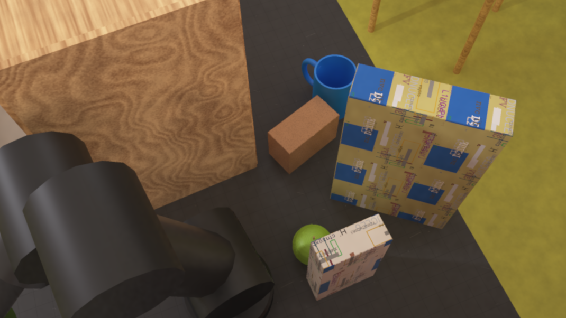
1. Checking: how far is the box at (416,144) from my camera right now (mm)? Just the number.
667
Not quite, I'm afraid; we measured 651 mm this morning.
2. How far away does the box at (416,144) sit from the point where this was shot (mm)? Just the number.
651
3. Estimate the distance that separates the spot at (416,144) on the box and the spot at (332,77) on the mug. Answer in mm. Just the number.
324
